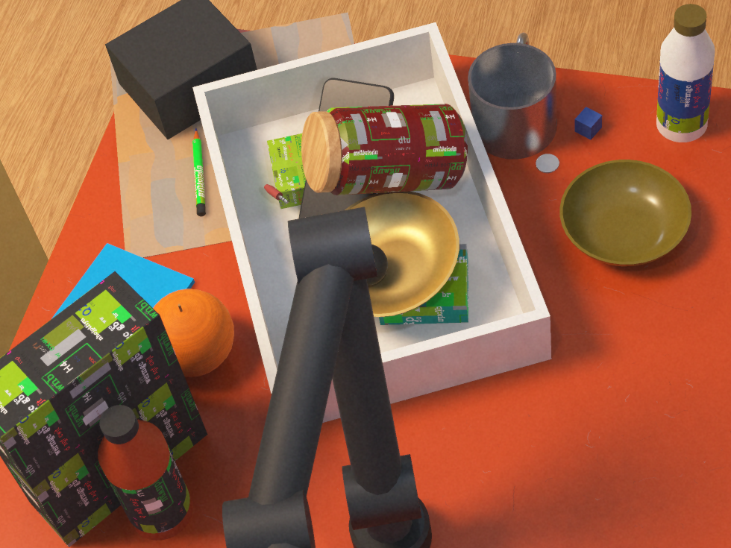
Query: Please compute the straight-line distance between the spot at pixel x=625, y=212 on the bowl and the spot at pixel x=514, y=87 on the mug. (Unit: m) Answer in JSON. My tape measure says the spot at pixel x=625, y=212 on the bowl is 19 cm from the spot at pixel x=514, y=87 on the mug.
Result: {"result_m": 0.19}
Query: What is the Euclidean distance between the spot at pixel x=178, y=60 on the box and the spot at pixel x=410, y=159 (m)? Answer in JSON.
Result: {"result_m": 0.32}
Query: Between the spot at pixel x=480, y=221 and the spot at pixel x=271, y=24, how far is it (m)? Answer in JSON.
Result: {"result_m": 1.16}
